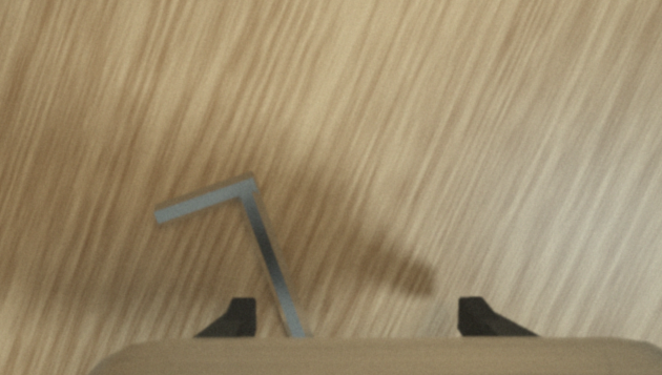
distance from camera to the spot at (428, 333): 152 mm
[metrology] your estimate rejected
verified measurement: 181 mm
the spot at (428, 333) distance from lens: 181 mm
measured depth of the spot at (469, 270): 178 mm
